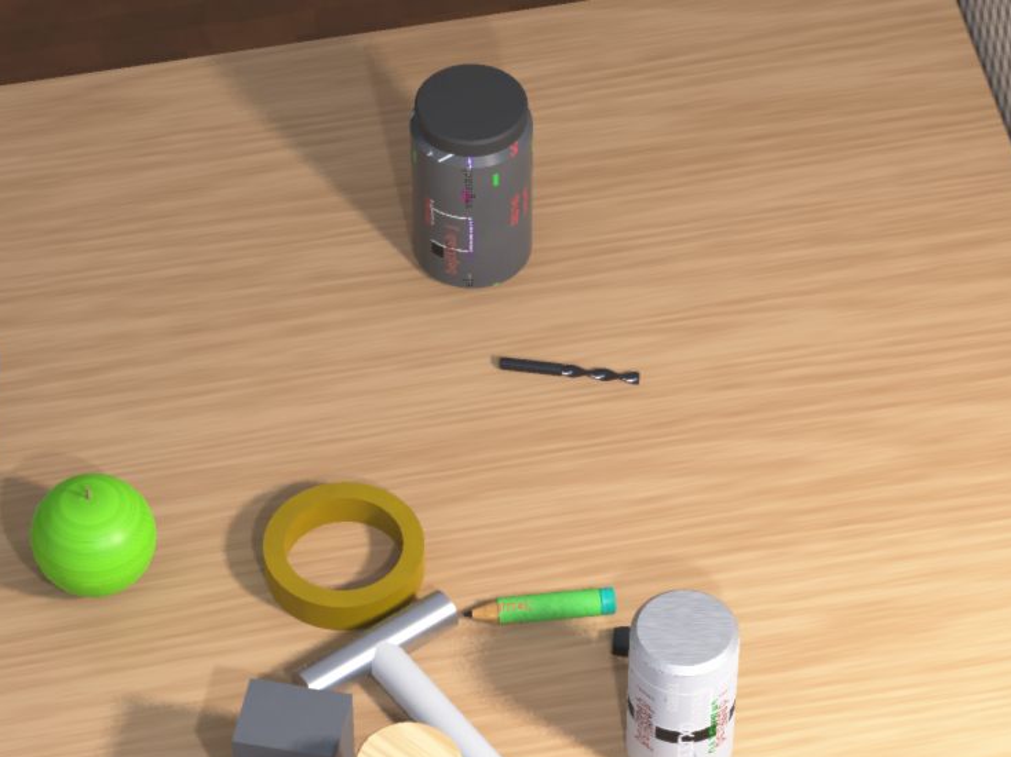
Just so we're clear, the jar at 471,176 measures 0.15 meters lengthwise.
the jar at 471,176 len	0.15 meters
